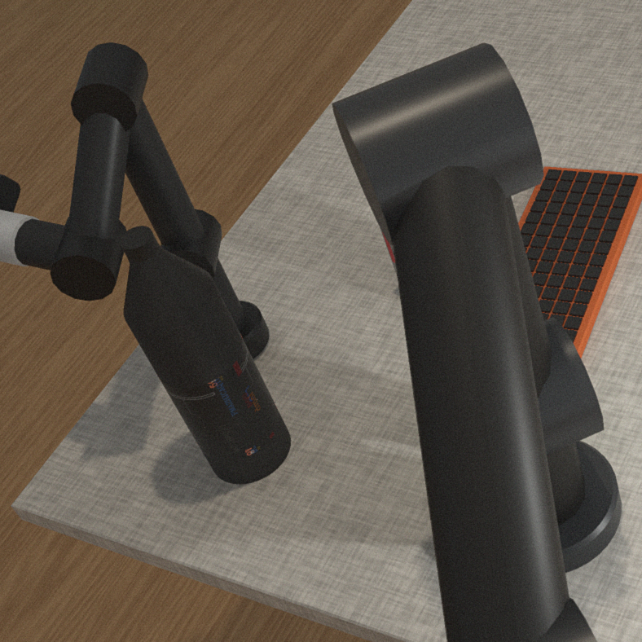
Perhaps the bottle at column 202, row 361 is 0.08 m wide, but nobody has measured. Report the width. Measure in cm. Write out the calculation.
Distance from the camera: about 122.9 cm
Endpoints: (156, 373), (238, 332)
Size in the image = sqrt((238 - 156)^2 + (373 - 332)^2) = 92 px
Focal length: about 1300 px
Actual size = distance from the camera * size in the image / focal length = 122.9 * 92 / 1300 = 8.7 cm
